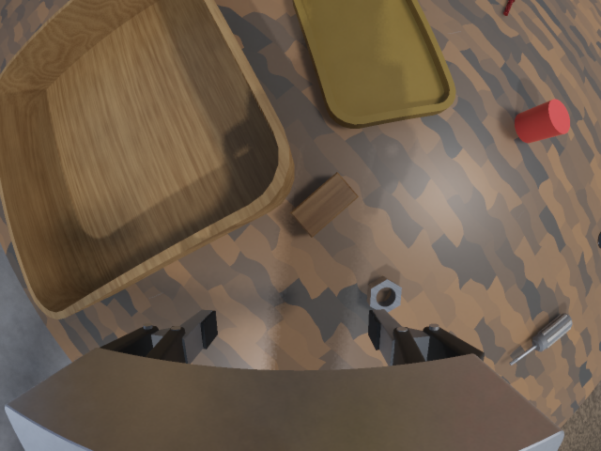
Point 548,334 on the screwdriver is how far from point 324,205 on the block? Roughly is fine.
28 centimetres.
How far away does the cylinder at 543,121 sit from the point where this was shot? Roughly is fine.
18 centimetres.
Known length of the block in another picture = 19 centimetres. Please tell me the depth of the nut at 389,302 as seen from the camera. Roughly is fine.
23 centimetres.
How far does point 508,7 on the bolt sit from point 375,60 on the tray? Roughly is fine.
20 centimetres.
